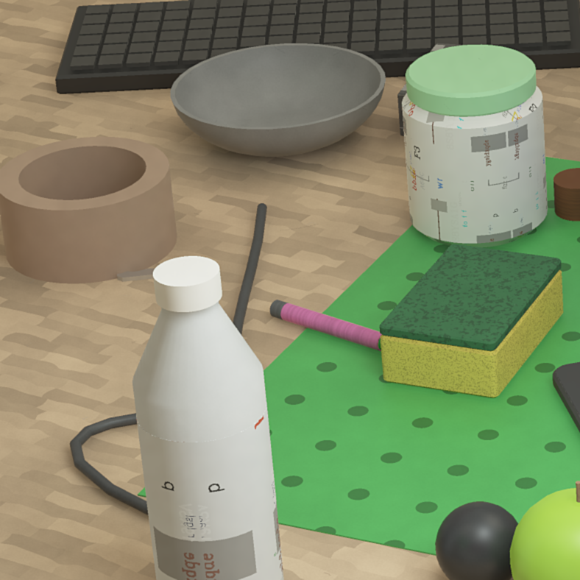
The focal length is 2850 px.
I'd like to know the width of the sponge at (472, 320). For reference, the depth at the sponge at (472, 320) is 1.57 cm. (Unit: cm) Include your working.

1.57 cm can't be right, so I'll go by the picture.
Depth ≈ 156.6 cm
Edges: (393, 310), (548, 331)
Apparent size = √((548 - 393)² + (331 - 310)²) = 156 px
Physical size = depth · apparent size / focal length = 156.6 · 156 / 2850 = 8.6 cm
